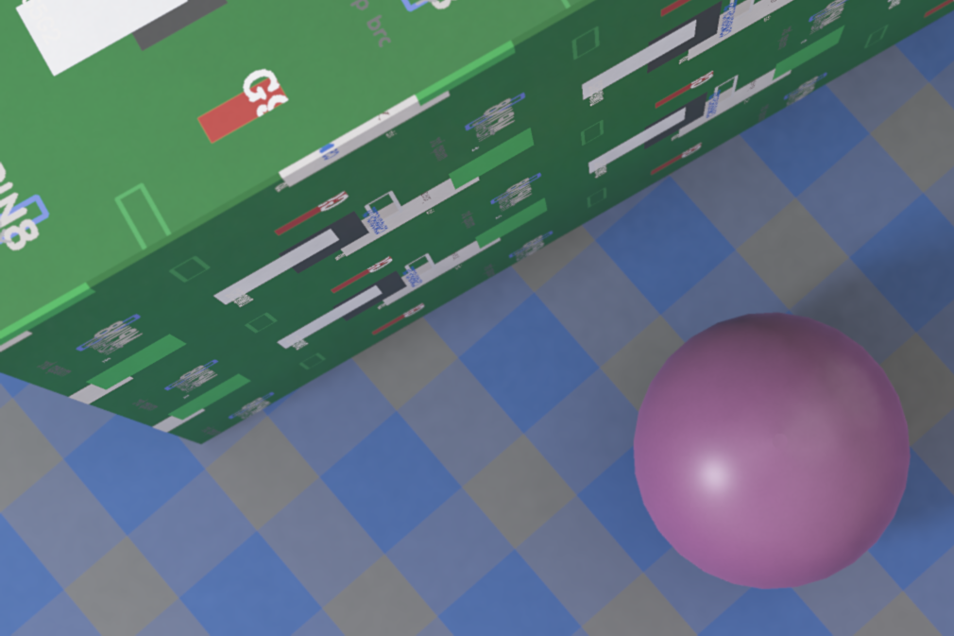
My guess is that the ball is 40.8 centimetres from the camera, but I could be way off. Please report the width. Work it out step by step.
Distance from the camera ~ 46.6 cm
Endpoints: (635, 458), (907, 442)
Apparent size = sqrt((907 - 635)**2 + (458 - 442)**2) = 272 px
Focal length ~ 2310 px
True size = distance from the camera * apparent size / focal length = 46.6 * 272 / 2310 = 5.5 cm
